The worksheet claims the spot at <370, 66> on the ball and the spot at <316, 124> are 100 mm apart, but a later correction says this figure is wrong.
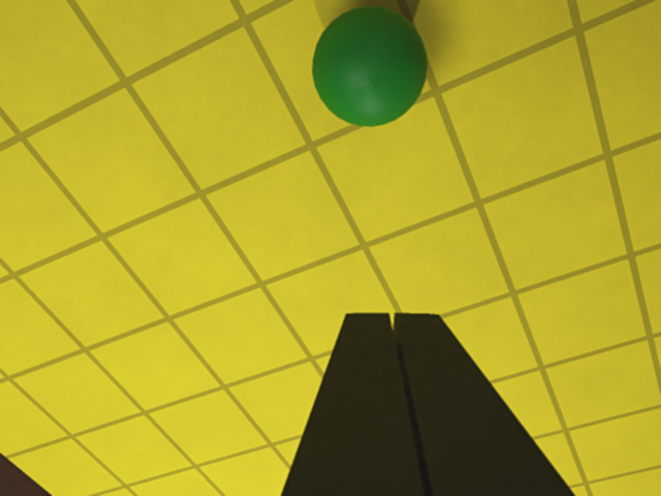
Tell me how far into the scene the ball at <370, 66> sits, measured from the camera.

193 mm, roughly.

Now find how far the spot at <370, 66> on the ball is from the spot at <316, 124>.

Roughly 60 mm.

